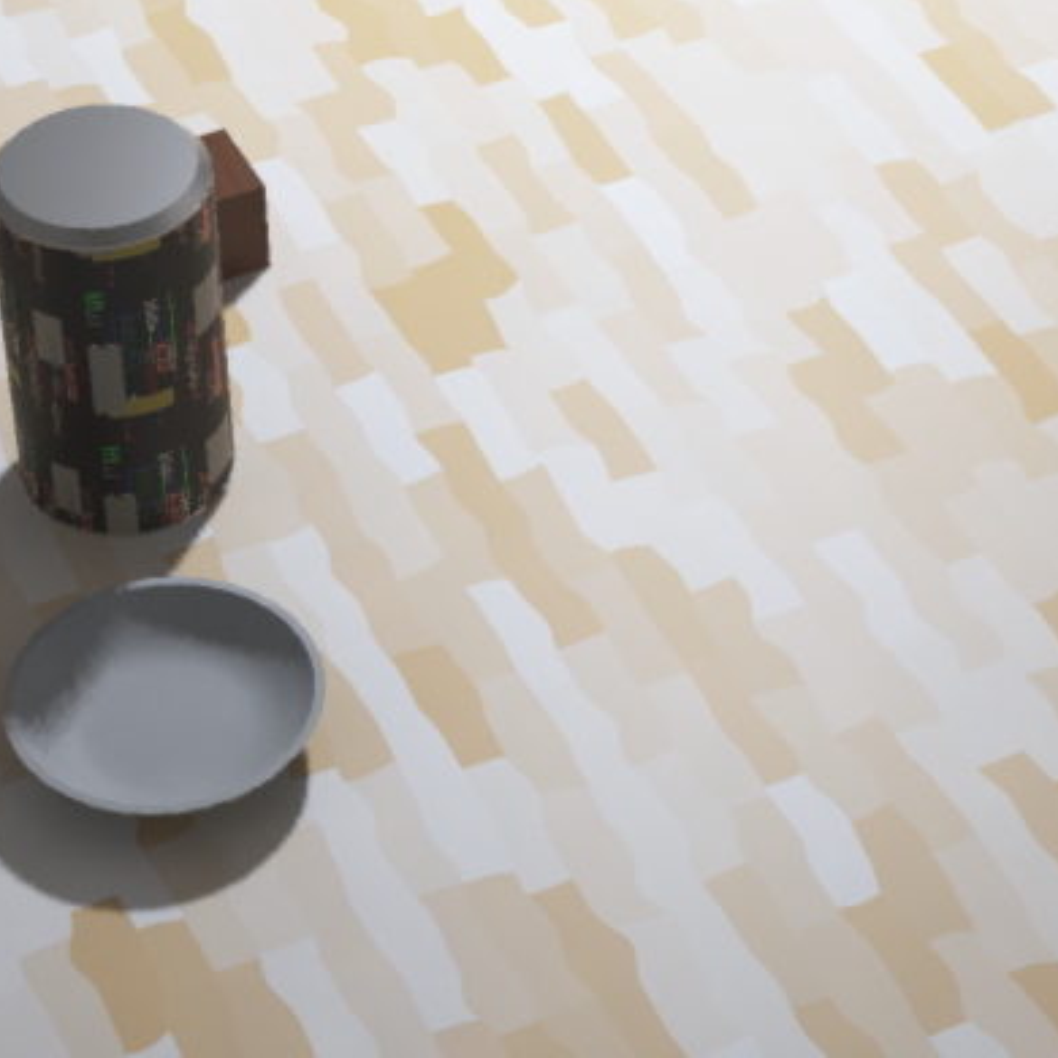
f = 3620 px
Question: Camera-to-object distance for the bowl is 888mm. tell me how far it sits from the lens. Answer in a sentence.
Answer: The stated value is 888mm.

